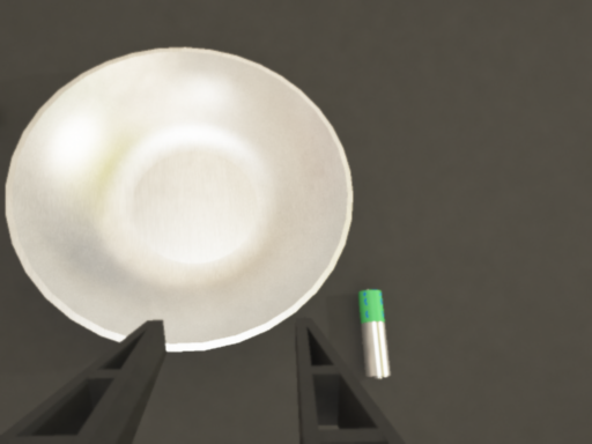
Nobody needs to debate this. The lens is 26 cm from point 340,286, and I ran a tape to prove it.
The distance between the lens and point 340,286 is 26 cm.
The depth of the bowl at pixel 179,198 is 25.7 cm.
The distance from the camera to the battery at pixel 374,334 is 23.8 cm.
